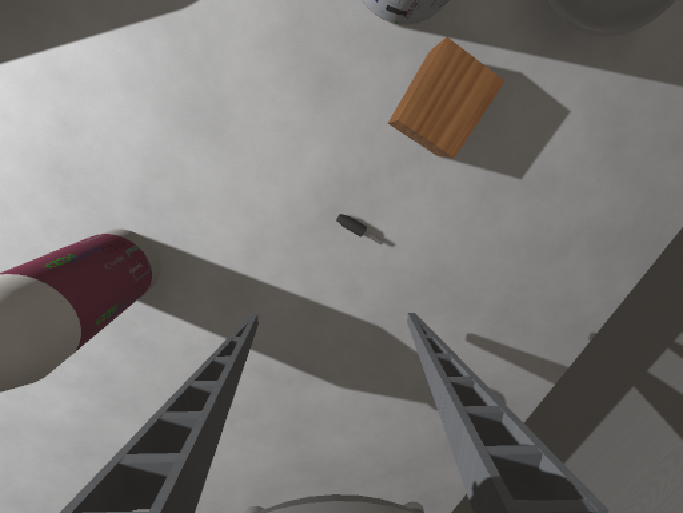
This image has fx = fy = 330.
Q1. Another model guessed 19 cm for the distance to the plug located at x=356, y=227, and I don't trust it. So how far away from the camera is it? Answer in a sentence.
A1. The camera is 25.3 cm from the plug located at x=356, y=227.

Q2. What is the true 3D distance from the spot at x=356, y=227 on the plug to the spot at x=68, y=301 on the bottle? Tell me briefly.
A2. Somewhere around 18.1 cm.

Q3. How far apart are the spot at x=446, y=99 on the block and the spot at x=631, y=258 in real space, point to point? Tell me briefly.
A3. About 22.9 cm.

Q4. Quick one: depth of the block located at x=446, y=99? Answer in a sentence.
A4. The block located at x=446, y=99 sits about 20.4 cm away.

